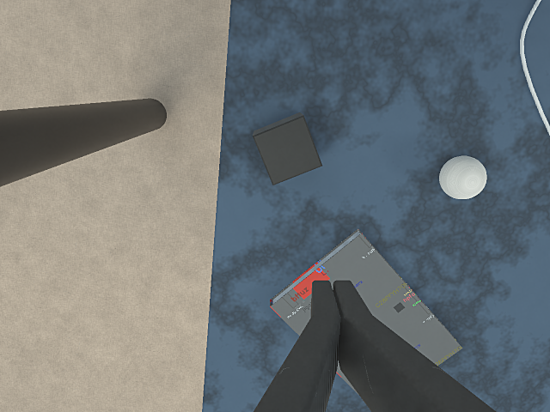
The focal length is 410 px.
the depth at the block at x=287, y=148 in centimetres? 37
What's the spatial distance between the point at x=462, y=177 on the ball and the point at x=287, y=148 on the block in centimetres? 16.8
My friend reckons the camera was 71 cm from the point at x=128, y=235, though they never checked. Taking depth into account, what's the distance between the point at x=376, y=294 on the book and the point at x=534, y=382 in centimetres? 24.2
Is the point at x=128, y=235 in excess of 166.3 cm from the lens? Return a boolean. False
